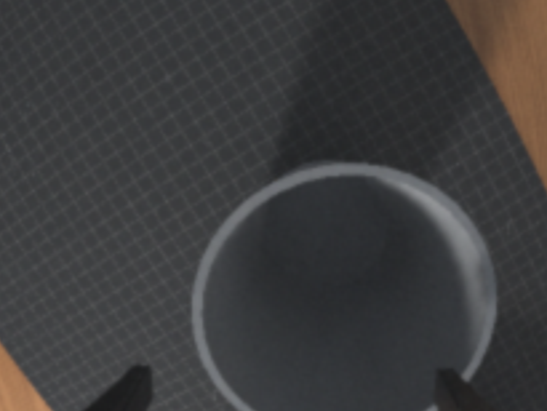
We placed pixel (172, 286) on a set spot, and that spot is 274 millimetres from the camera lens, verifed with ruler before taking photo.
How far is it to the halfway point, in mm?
137
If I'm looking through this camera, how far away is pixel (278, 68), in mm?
251
